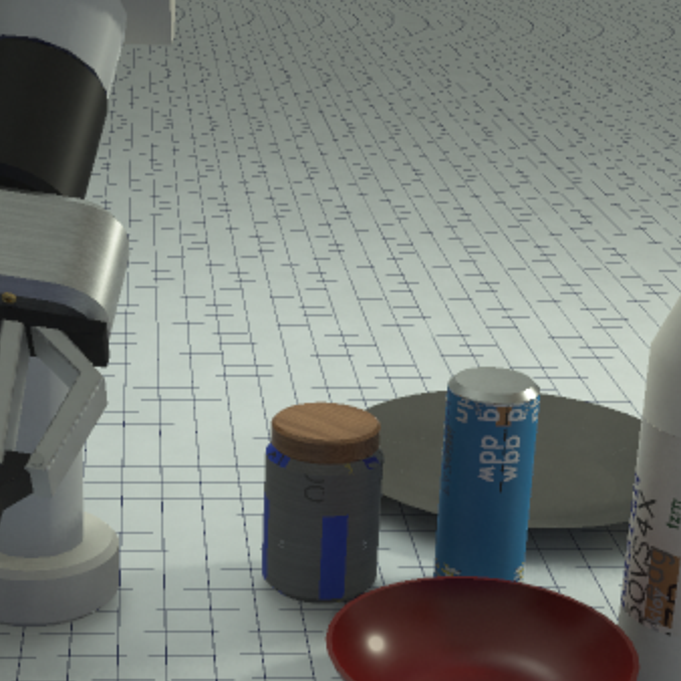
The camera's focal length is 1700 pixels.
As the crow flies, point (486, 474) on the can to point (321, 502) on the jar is 9.5 cm.
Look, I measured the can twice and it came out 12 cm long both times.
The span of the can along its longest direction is 12 cm.
